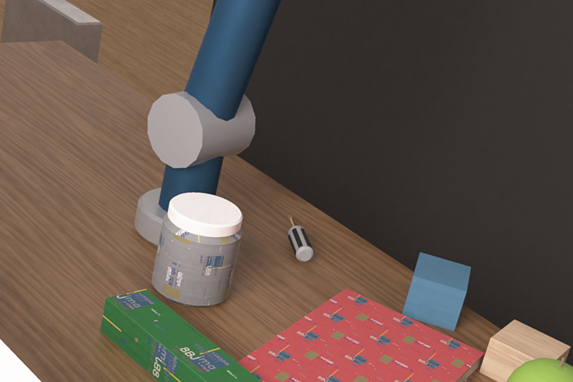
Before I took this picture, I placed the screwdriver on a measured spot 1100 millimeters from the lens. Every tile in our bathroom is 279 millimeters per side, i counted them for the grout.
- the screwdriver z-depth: 1100 millimeters.
